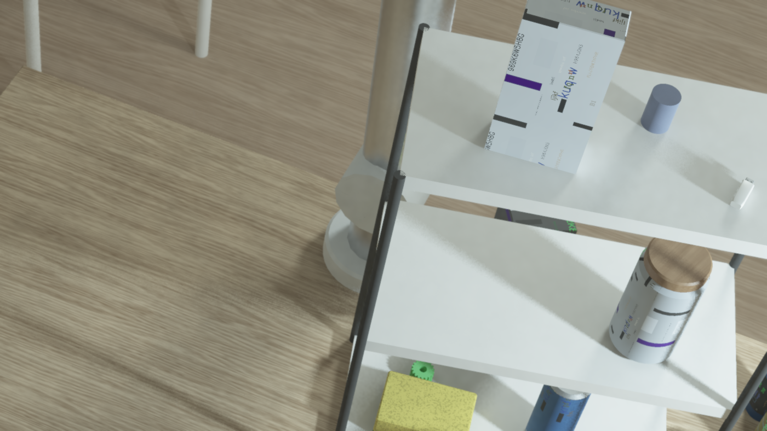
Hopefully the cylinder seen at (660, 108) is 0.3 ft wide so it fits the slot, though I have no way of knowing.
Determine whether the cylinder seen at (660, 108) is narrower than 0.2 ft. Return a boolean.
true
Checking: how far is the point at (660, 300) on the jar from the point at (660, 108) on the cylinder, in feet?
0.7
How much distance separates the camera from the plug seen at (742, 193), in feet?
4.6
